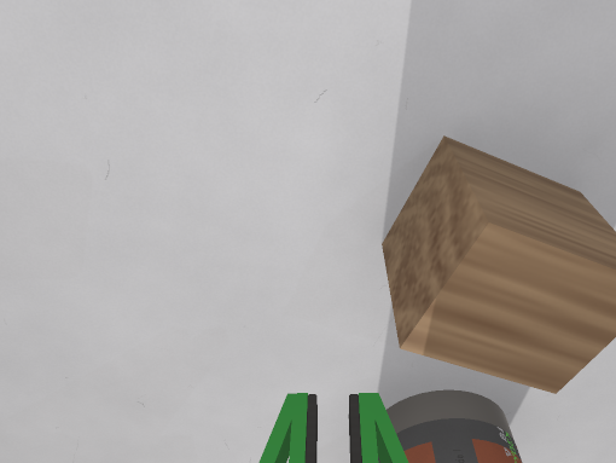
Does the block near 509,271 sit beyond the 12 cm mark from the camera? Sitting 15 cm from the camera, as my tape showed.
Yes
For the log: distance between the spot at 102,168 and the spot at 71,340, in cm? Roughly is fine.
~11 cm
